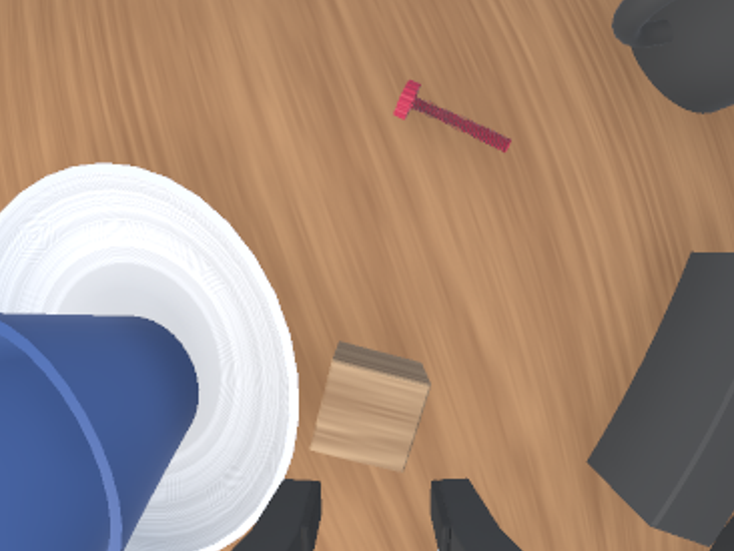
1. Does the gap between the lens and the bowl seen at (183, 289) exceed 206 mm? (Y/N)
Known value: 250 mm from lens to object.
Y
